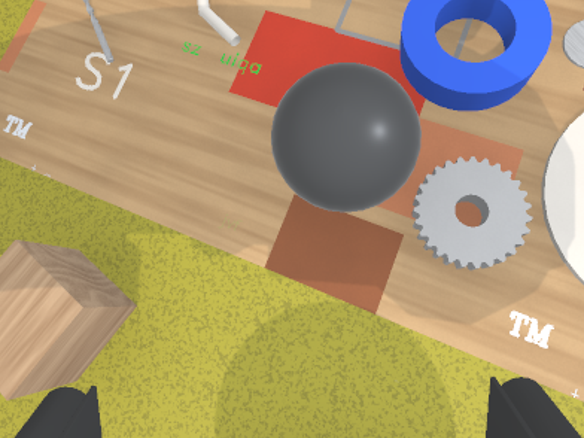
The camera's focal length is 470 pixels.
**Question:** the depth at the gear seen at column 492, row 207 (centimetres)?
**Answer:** 18

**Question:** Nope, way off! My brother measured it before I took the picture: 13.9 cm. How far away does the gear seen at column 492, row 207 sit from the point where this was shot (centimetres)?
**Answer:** 13.9

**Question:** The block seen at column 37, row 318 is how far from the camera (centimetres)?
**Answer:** 13.6

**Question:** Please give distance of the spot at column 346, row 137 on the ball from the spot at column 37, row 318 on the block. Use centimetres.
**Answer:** 9.9

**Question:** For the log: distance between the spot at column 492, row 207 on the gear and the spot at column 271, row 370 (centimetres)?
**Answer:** 8.4

